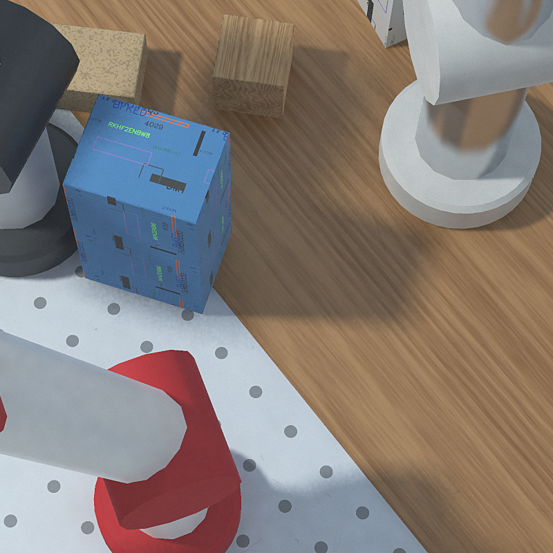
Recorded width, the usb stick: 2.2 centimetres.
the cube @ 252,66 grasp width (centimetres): 5.3
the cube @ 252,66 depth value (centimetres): 119.7
